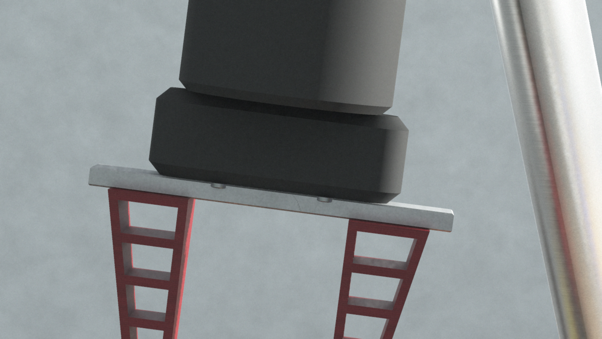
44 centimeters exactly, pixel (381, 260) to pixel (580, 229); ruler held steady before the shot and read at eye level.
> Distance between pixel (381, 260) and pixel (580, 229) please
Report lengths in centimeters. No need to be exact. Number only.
44
